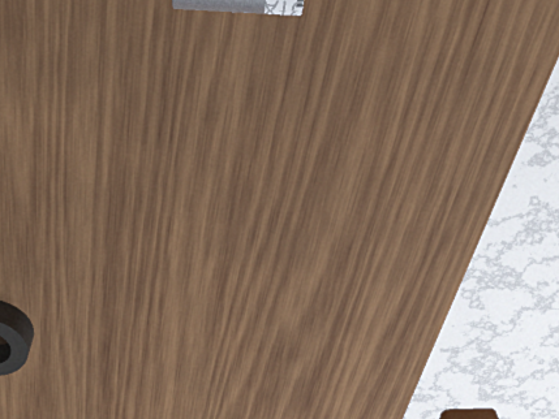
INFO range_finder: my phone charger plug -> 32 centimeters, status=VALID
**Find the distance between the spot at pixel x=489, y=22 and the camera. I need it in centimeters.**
Approximately 41.7 centimeters

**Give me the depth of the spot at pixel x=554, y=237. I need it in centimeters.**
Approximately 129.2 centimeters

